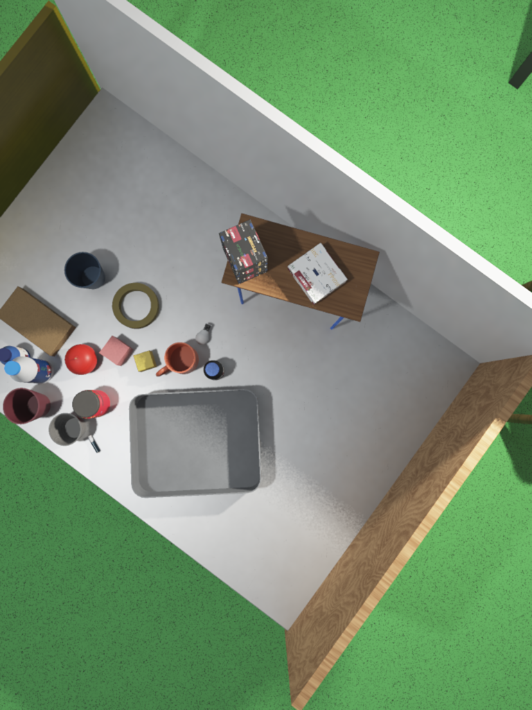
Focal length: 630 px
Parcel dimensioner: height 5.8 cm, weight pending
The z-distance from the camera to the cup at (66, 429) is 150.6 cm.
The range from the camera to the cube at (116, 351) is 147.3 cm.
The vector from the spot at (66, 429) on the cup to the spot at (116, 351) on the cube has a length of 22.7 cm.
